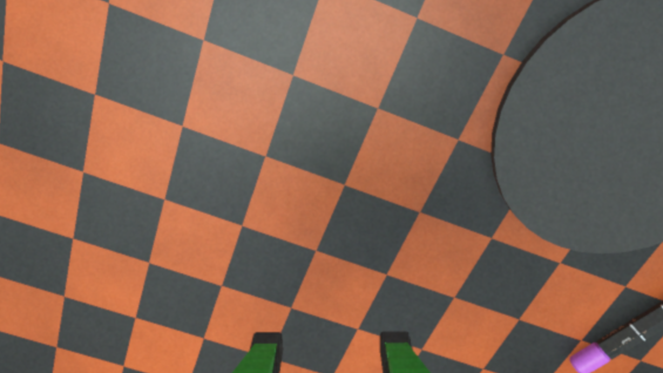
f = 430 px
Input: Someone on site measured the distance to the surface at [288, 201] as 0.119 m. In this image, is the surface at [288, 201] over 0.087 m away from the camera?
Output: Yes.
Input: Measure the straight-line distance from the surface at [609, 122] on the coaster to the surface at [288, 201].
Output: Approximately 0.084 m.
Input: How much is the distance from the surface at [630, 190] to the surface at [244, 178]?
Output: Approximately 0.102 m.
